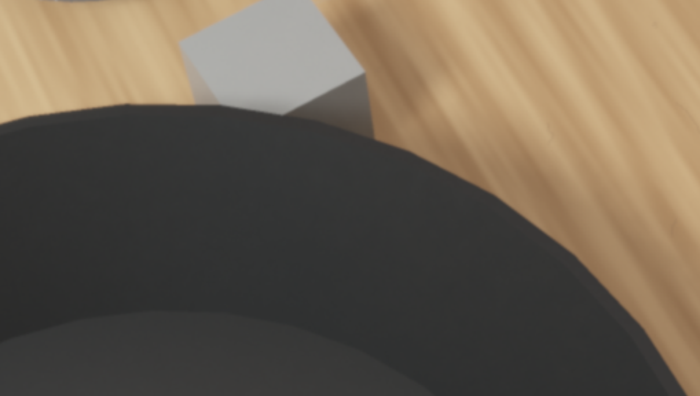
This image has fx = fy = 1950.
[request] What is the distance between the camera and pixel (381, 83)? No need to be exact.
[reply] About 47 centimetres.
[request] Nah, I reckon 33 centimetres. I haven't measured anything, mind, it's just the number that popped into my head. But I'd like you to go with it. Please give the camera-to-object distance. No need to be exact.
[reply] Its depth is about 47 centimetres.
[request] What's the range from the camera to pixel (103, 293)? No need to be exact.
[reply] Approximately 43 centimetres.
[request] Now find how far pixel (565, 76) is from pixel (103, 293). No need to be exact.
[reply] They're about 12 centimetres apart.
